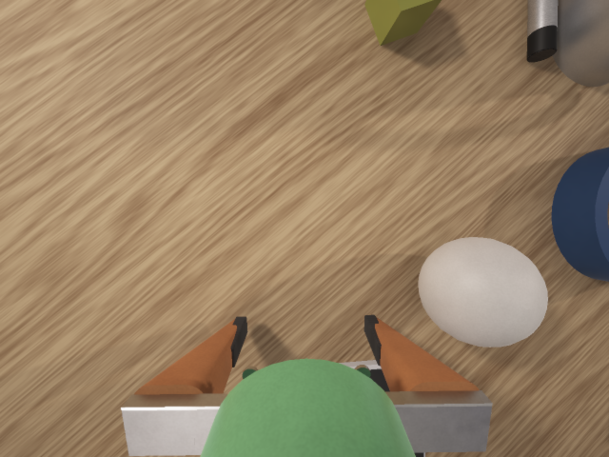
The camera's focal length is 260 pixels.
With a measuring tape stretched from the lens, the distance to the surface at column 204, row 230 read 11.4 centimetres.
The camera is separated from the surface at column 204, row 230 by 11.4 centimetres.
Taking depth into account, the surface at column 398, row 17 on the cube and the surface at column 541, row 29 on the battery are 7.7 centimetres apart.
